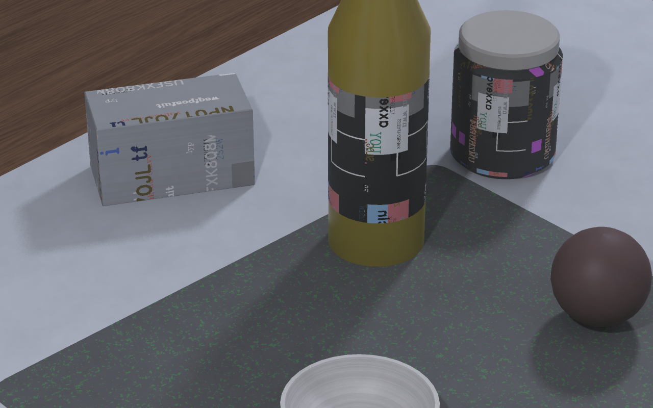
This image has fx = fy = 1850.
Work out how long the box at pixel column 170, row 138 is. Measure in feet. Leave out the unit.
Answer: 0.4
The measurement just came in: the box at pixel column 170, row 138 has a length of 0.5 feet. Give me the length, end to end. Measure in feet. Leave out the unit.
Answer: 0.5
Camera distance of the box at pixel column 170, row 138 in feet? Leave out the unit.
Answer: 5.5
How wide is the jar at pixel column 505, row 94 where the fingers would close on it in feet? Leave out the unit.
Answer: 0.3
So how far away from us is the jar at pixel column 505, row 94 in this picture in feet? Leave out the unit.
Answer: 5.5
